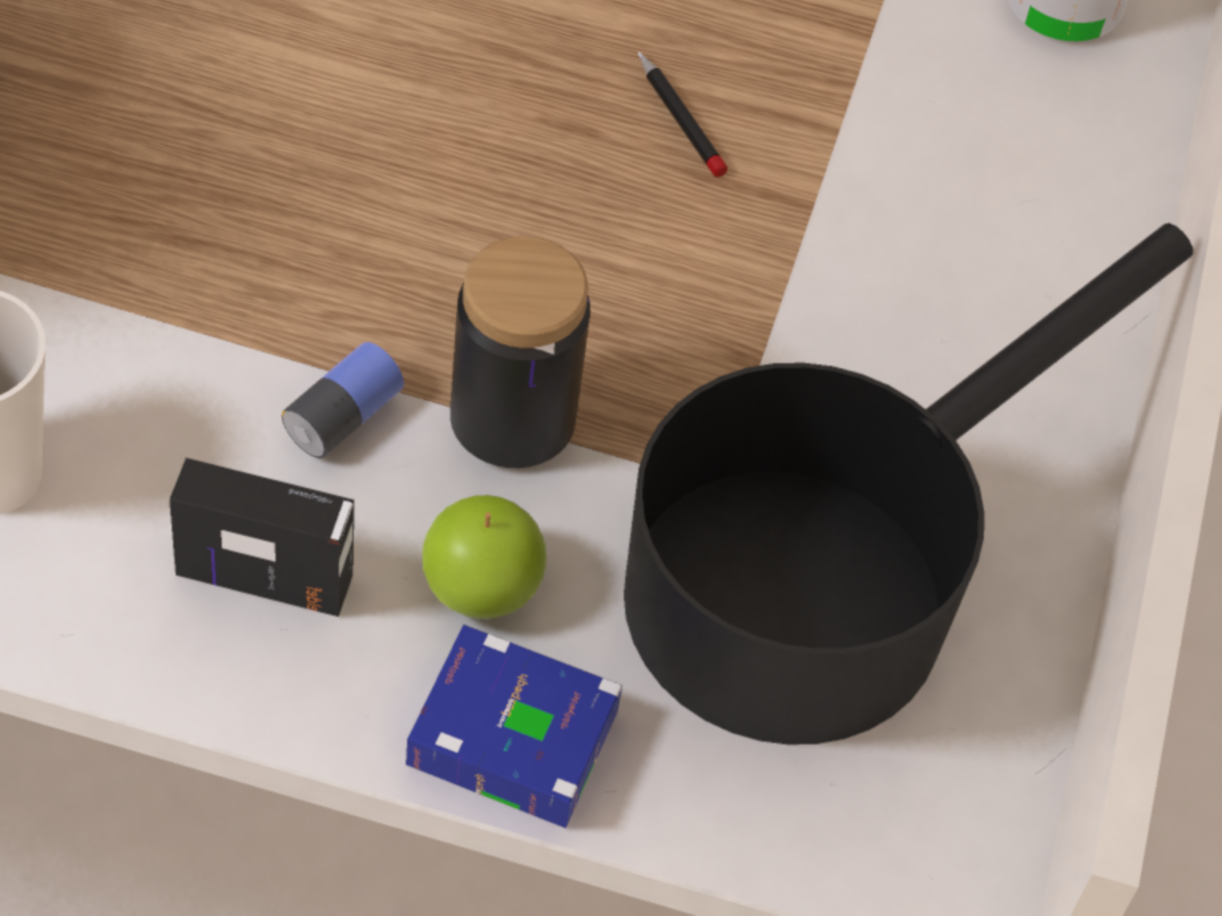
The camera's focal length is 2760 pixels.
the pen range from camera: 1.6 meters
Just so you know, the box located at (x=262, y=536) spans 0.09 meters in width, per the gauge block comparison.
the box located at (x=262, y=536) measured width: 0.09 meters
